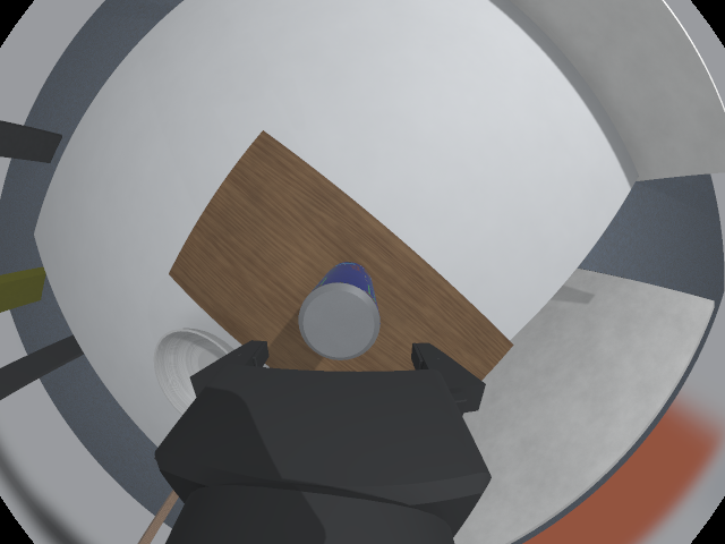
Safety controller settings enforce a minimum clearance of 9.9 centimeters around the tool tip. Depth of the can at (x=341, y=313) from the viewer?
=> 16.2 centimeters
